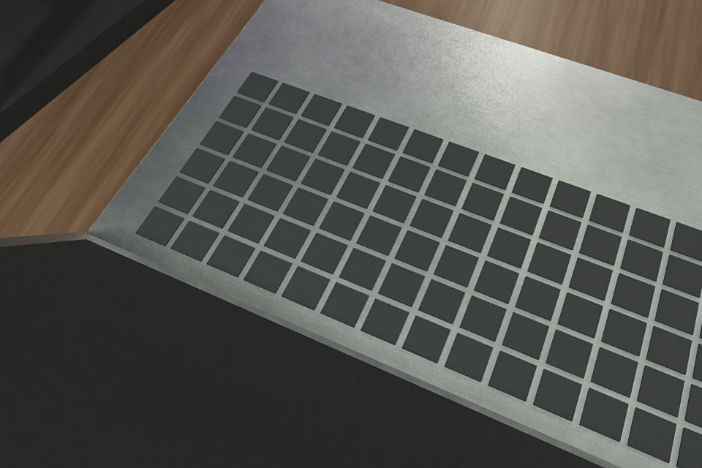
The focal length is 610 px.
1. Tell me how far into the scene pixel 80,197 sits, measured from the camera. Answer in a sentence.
That's 30.8cm.
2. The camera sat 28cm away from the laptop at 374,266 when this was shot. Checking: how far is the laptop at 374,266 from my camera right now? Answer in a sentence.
You said it's 28cm.
